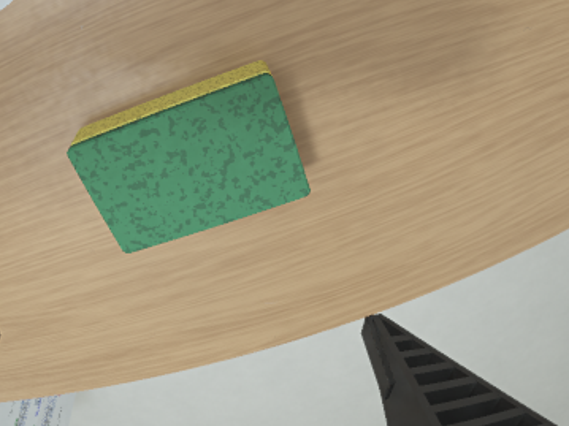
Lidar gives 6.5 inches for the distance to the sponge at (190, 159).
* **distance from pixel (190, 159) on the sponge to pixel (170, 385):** 50.9 inches
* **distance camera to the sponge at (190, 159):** 6.5 inches
